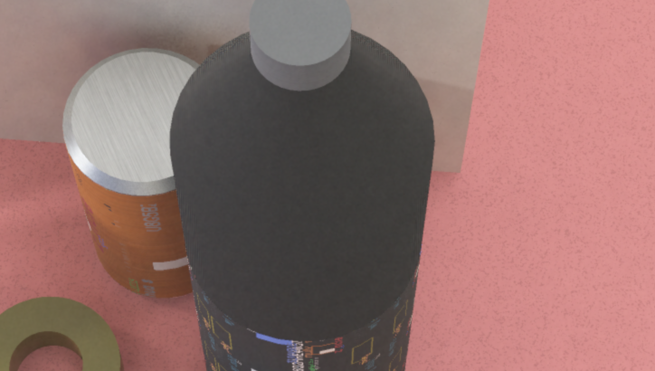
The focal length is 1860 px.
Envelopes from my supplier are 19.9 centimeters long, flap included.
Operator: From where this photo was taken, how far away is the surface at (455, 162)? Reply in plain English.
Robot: Roughly 85.6 centimeters.
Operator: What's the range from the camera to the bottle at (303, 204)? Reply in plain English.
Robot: 58.3 centimeters, roughly.
